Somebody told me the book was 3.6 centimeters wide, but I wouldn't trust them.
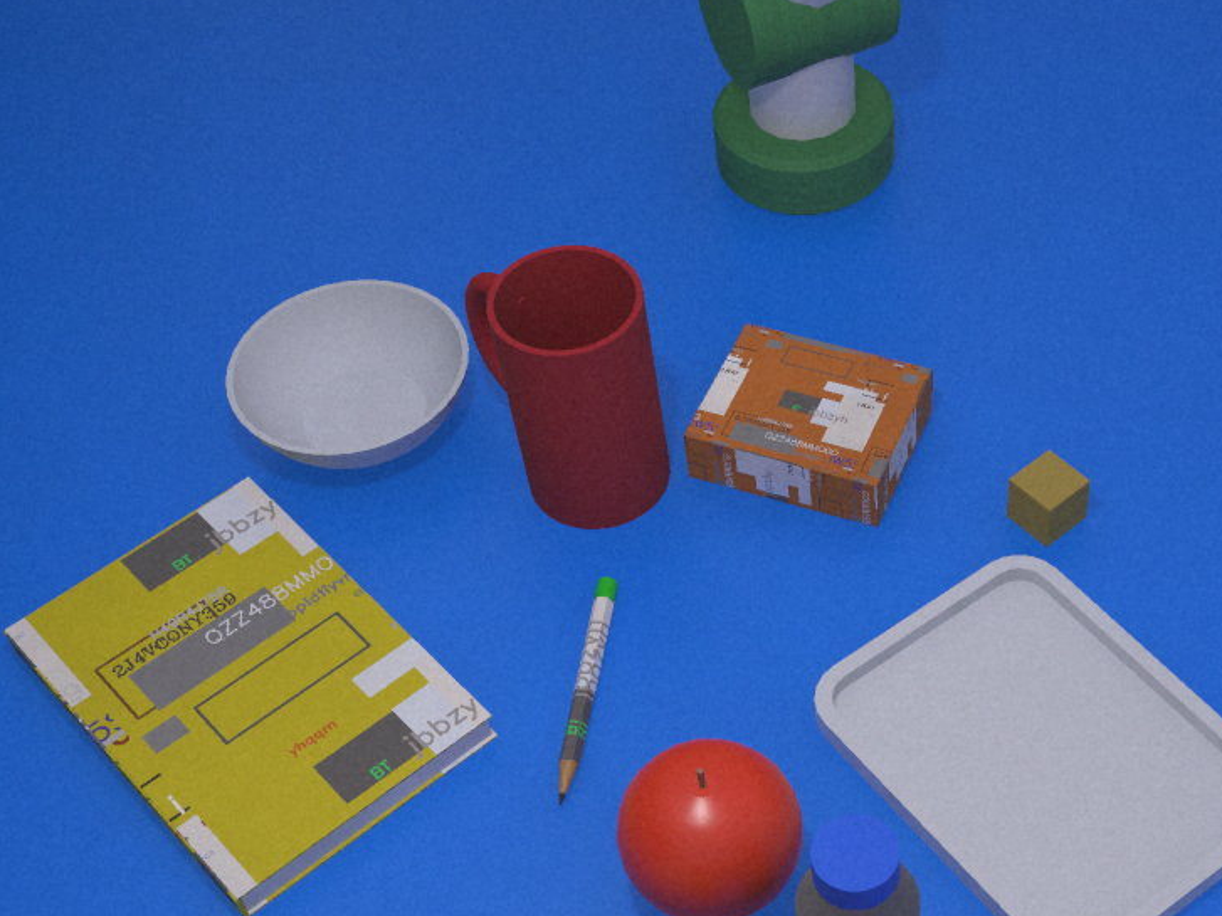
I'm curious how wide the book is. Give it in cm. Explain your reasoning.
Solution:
Distance from the camera ≈ 80.9 cm
Edge pixels: (131, 786), (360, 588)
Apparent size = sqrt((360 - 131)^2 + (786 - 588)^2) = 303 px
Focal length ≈ 1930 px
Physical size = distance from the camera * apparent size / focal length = 80.9 * 303 / 1930 = 12.7 cm
